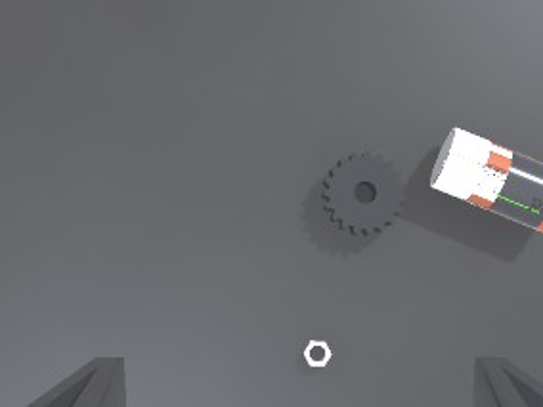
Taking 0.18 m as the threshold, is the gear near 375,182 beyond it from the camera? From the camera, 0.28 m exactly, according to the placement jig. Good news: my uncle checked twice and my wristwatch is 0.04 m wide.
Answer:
yes
